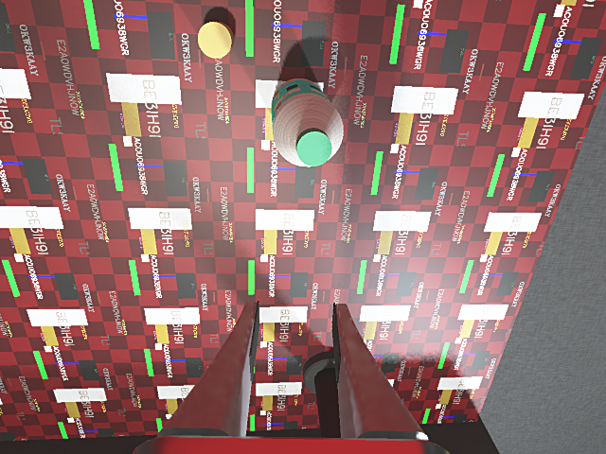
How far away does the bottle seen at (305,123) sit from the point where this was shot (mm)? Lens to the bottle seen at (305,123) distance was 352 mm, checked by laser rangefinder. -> 352 mm.
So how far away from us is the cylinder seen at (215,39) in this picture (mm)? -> 417 mm.
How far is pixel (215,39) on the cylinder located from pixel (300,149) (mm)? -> 177 mm.
